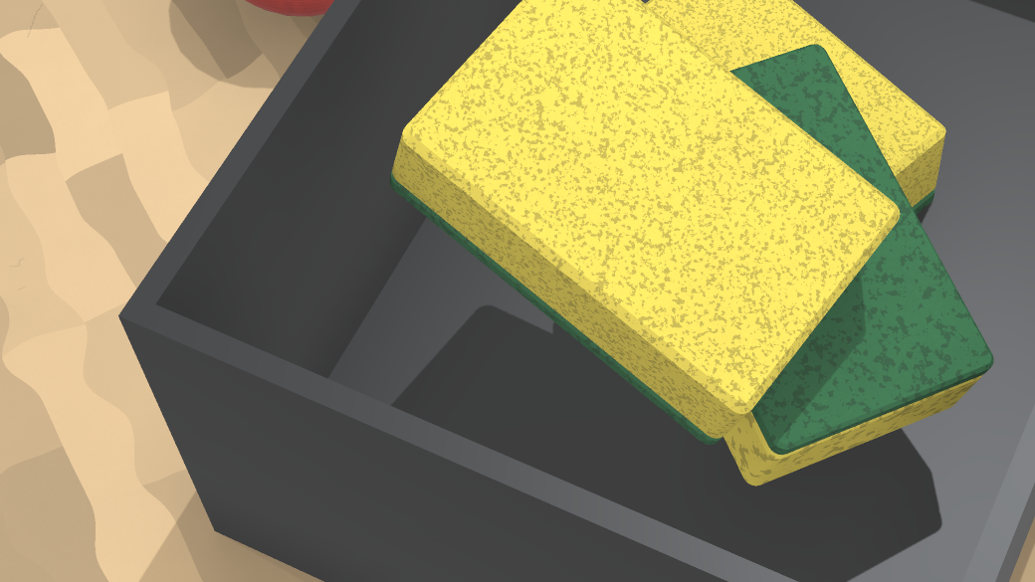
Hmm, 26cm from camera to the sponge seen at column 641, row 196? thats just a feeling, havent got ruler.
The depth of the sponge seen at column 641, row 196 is 50cm.
